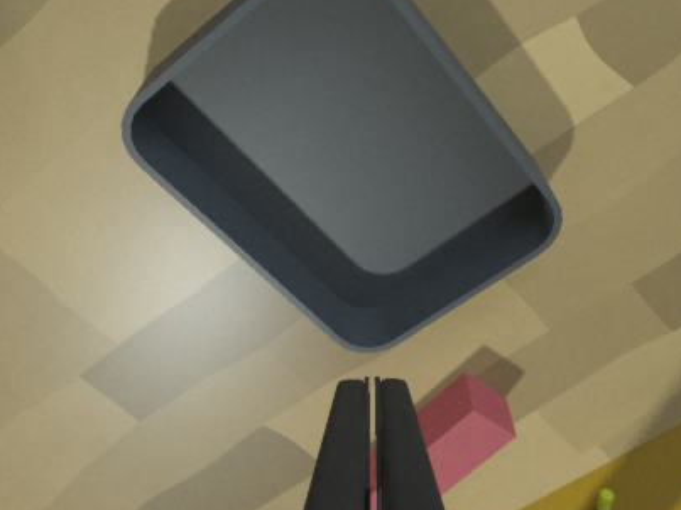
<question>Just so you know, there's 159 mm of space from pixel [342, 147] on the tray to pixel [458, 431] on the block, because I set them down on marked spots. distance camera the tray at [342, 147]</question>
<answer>295 mm.</answer>
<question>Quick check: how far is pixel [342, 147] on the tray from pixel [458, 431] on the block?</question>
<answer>159 mm.</answer>
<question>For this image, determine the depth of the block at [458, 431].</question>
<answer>360 mm.</answer>
